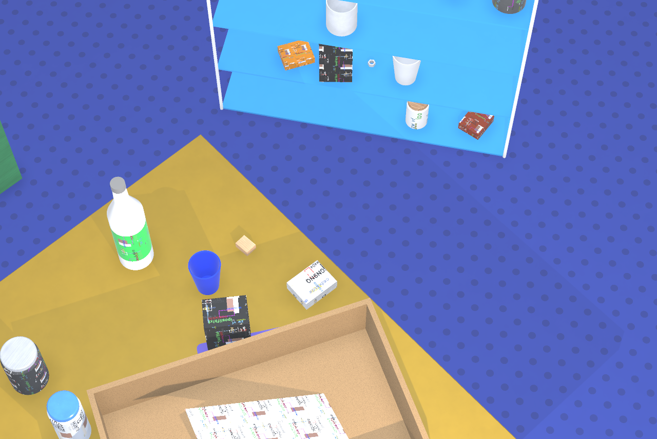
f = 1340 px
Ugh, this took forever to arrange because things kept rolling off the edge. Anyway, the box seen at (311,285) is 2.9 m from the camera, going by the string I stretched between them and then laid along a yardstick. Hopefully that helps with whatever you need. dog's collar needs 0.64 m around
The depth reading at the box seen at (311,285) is 2.9 m.
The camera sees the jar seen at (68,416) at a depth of 2.62 m.
